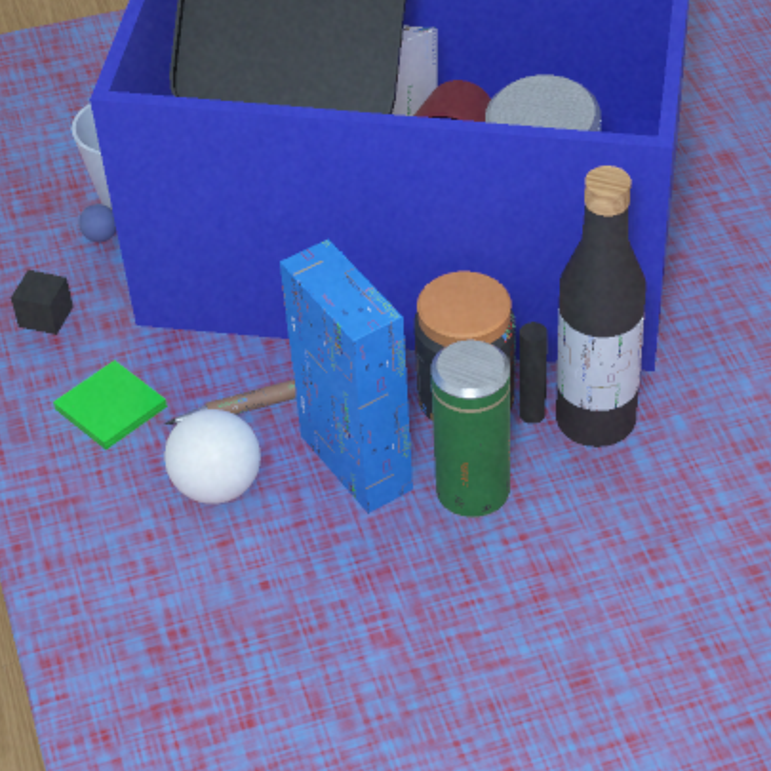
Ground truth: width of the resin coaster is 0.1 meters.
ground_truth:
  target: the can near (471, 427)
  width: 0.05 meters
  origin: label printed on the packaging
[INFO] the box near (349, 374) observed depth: 1.3 meters
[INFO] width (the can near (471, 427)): 0.05 meters
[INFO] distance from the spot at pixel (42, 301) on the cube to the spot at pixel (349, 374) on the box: 0.32 meters
